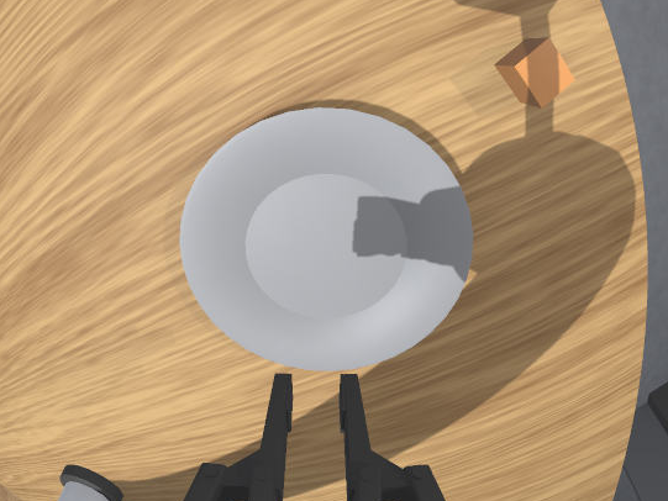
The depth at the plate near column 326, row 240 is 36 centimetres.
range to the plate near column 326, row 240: 36 centimetres
